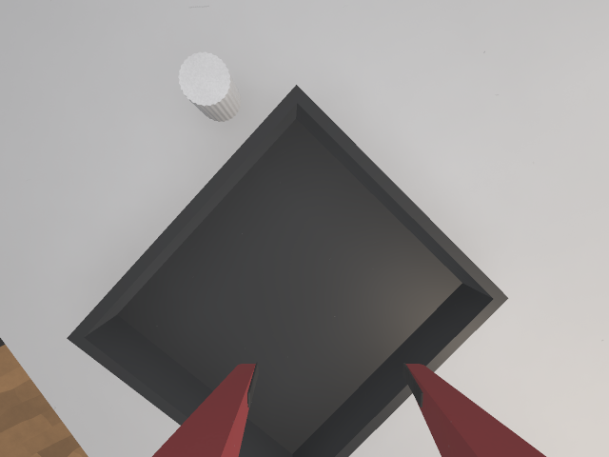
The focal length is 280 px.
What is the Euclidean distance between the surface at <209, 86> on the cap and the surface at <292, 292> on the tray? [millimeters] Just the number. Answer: 122
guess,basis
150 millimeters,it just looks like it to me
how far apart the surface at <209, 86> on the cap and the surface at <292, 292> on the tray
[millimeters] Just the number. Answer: 122
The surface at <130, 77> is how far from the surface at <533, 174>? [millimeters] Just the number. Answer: 249
